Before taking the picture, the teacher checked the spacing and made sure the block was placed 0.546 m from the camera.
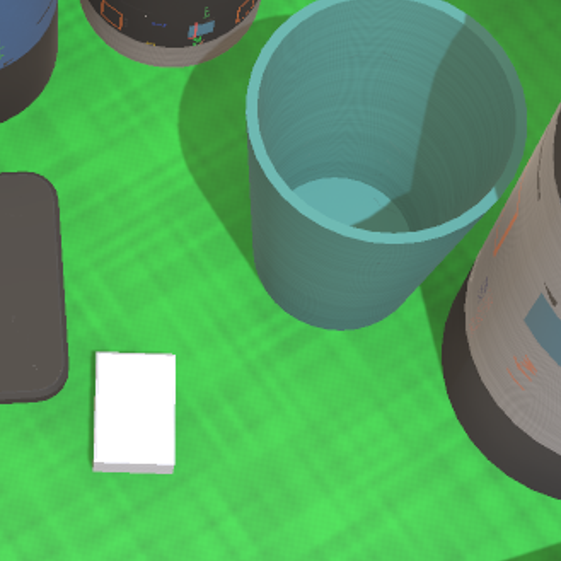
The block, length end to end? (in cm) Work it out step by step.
Depth ≈ 54.6 cm (given)
Opposite edges: (133, 471), (136, 353)
Apparent span = √((136 − 133)² + (471 − 353)²) = 118 px
Focal length ≈ 2120 px
Real span = depth × apparent span ÷ focal length = 54.6 × 118 ÷ 2120 = 3.0 cm
